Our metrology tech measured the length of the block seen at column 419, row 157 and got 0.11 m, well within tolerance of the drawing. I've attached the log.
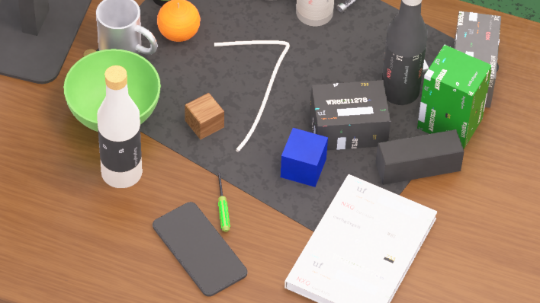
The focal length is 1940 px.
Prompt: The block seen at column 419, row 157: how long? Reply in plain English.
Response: The longest visible dimension of the block seen at column 419, row 157 is 0.11 m.

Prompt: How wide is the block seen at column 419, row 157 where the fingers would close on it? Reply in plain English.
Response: The physical width of the block seen at column 419, row 157 comes out to 0.05 m.

